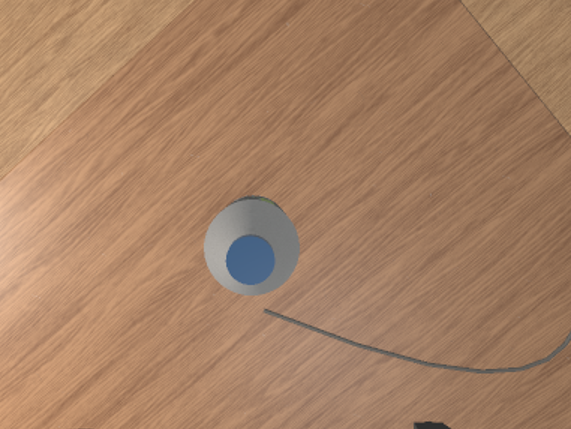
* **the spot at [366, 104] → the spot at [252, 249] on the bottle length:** 26.3 centimeters
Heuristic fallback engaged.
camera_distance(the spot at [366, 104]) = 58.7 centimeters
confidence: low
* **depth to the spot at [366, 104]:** 56 centimeters
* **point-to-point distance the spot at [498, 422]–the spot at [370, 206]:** 25.2 centimeters
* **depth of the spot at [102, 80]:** 122 centimeters
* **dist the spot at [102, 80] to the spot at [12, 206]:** 73.7 centimeters
